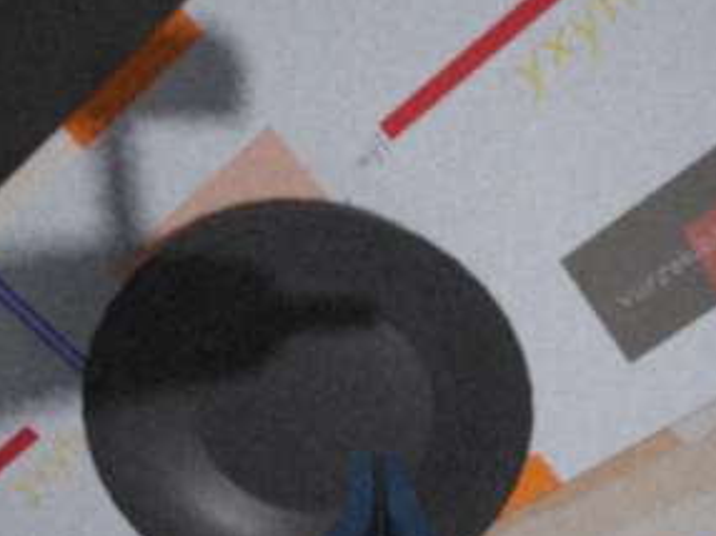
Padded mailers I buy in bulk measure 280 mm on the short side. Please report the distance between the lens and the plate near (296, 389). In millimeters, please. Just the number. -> 273
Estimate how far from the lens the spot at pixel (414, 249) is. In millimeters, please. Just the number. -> 239
